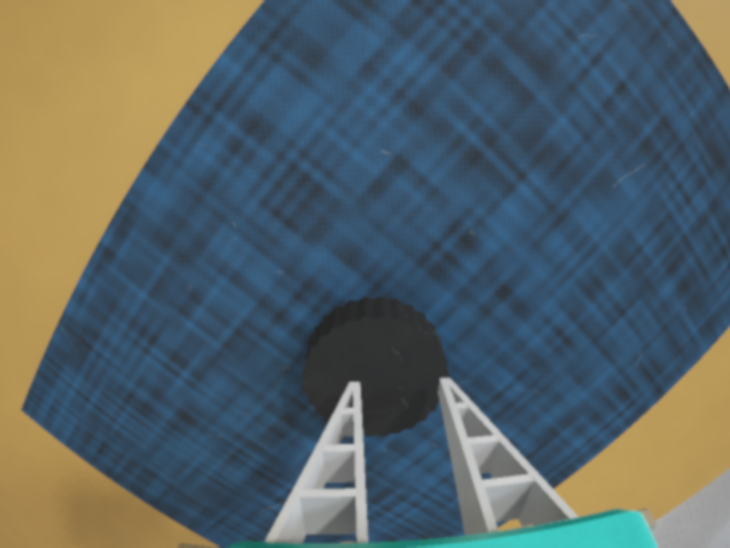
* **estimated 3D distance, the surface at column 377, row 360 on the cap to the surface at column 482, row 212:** 2.4 inches
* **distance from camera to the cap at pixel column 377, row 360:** 6 inches
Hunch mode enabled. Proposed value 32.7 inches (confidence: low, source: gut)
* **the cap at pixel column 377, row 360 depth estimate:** 6 inches
